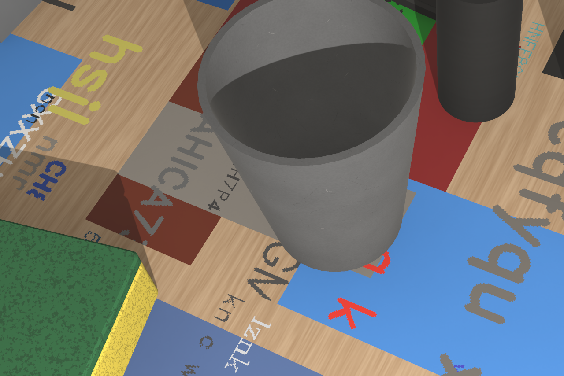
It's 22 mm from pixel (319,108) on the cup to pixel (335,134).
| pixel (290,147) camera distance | 533 mm. |
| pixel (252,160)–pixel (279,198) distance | 36 mm. |
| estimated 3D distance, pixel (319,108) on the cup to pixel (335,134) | 22 mm. |
